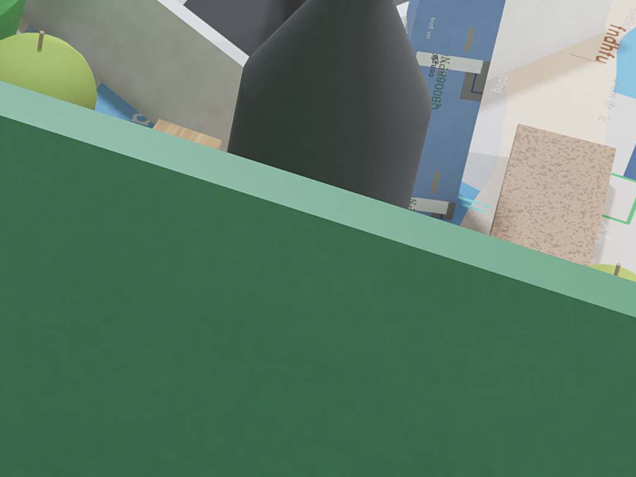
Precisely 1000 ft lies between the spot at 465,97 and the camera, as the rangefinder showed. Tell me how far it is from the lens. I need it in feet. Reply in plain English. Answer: I think there's been a mix-up: it looks like 6.3 ft, not 1000 ft.
